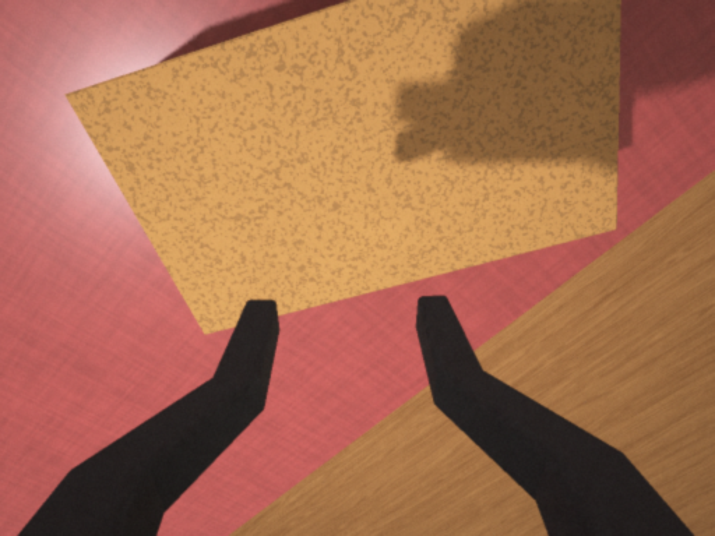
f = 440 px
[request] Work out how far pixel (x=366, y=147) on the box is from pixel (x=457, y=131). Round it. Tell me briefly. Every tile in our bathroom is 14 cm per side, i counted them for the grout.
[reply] That's roughly 4 cm.
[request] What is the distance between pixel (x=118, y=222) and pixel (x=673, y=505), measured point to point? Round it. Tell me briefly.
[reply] Roughly 256 cm in a straight line.
